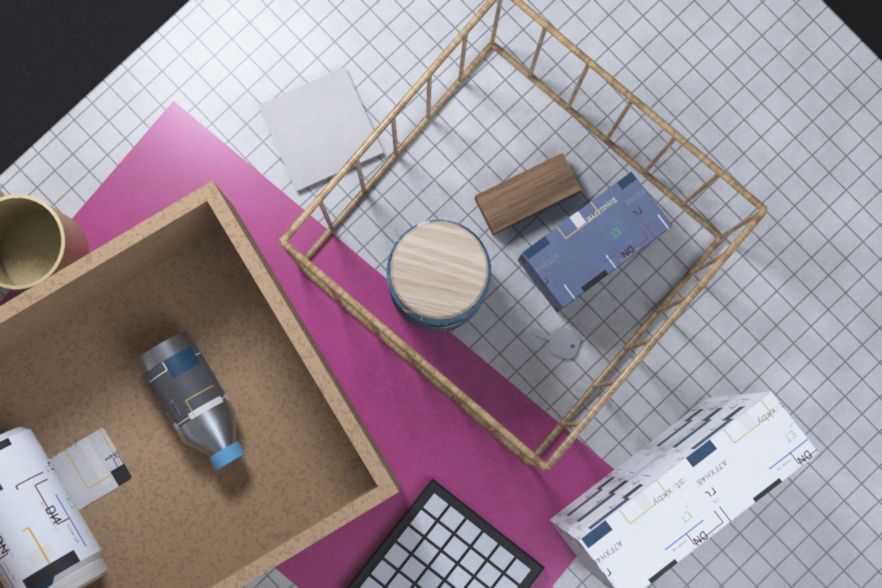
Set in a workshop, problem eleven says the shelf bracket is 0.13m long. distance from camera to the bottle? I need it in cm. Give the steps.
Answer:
Actual size ≈ 12.2 cm
Edges: (160, 344), (230, 462)
Size in the image = √((230 − 160)² + (462 − 344)²) = 137 px
Focal length ≈ 1780 px
Distance from the camera = focal length × actual size ÷ size in the image = 1780 × 12.2 ÷ 137 = 158.5 cm
